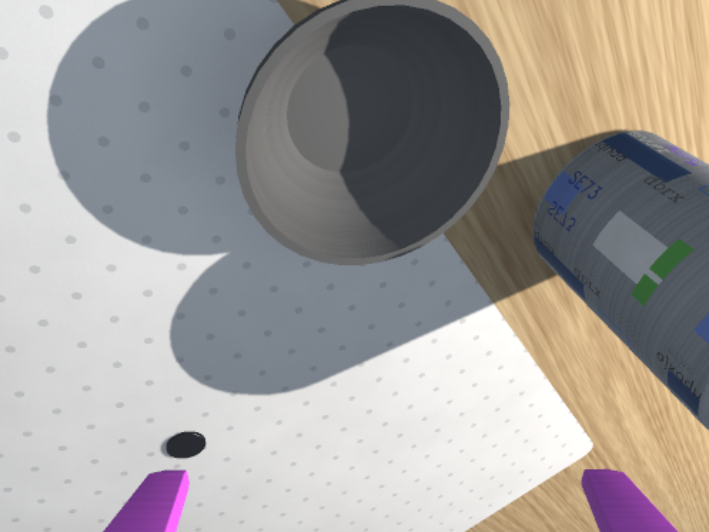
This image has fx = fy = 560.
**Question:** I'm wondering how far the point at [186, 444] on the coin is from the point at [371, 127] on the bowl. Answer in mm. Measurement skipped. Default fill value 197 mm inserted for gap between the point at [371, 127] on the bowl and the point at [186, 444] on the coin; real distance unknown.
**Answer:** The distance is about 180 mm.

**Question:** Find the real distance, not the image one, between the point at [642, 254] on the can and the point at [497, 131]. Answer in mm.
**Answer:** approx 71 mm

